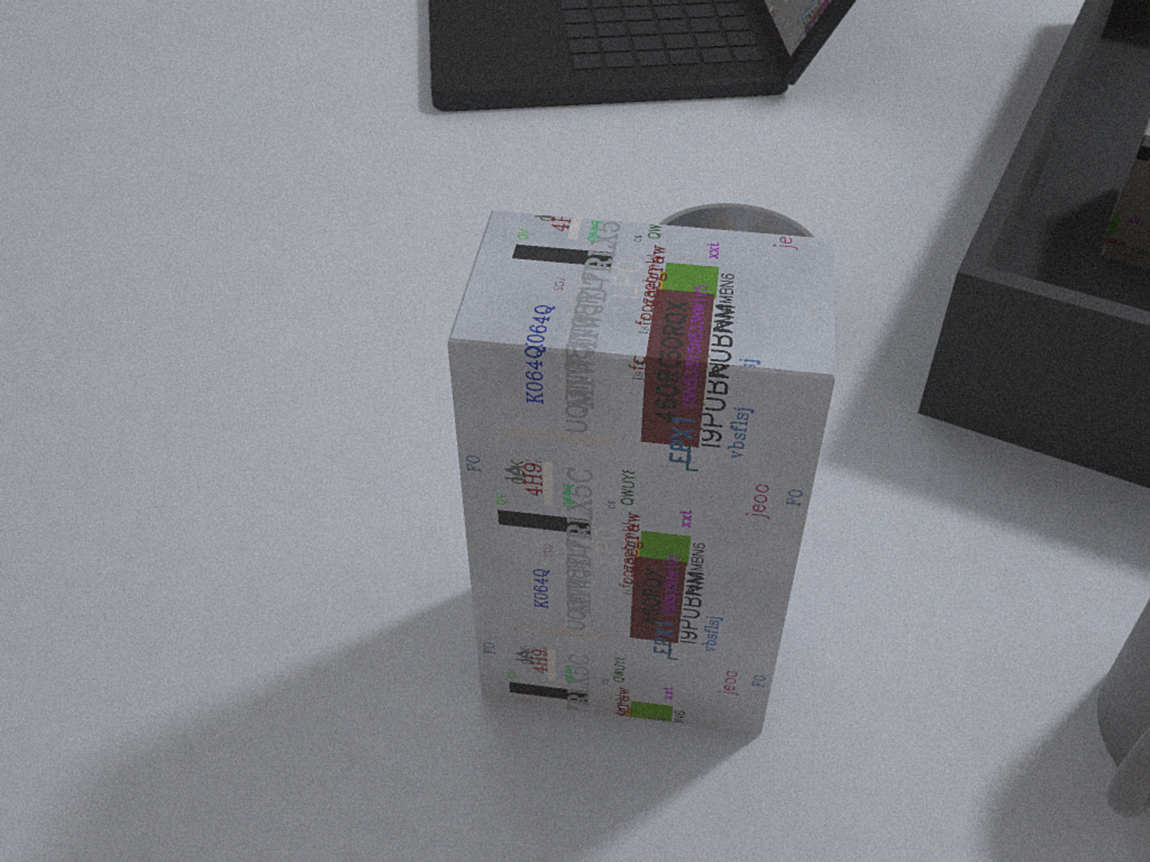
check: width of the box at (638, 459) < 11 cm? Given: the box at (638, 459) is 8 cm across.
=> yes
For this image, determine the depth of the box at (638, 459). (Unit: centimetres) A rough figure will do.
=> 27
